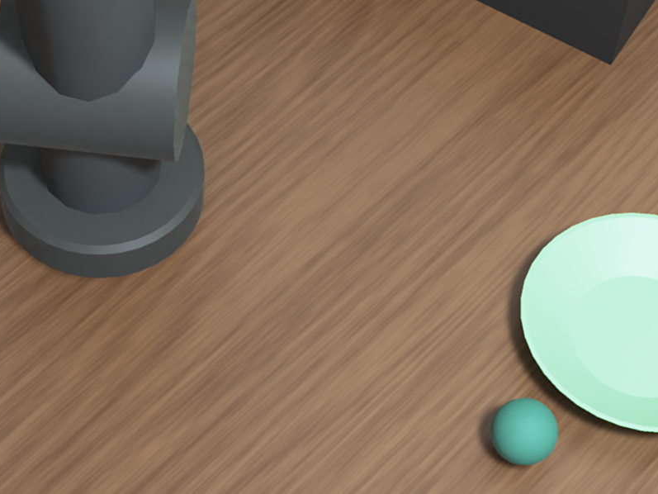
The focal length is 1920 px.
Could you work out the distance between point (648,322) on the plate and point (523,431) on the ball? 0.137 meters.
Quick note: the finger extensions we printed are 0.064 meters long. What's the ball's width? 0.039 meters.
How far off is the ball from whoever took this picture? 1.123 meters.
